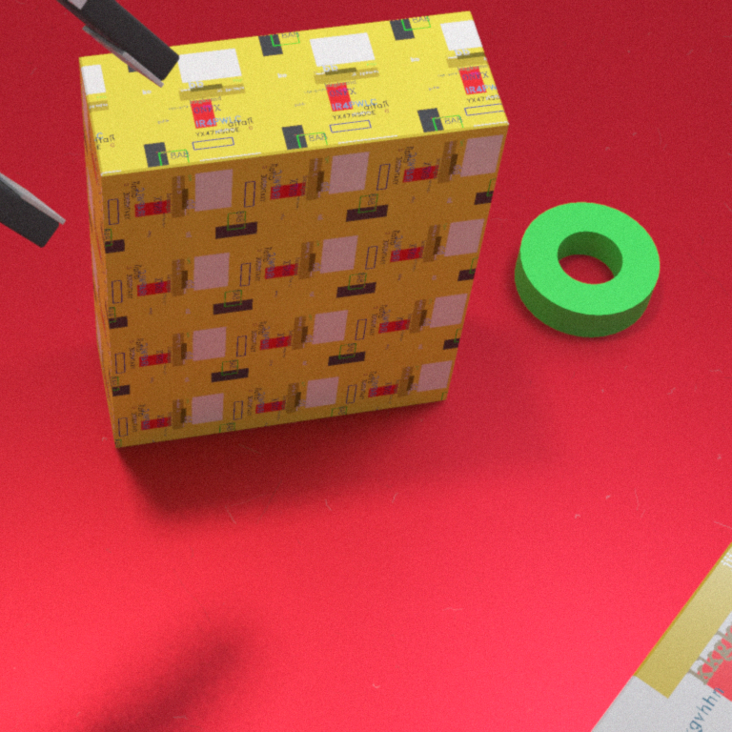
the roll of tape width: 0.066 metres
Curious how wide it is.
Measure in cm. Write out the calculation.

True size ≈ 6.6 cm (from the question)
So the width is 6.6 cm.
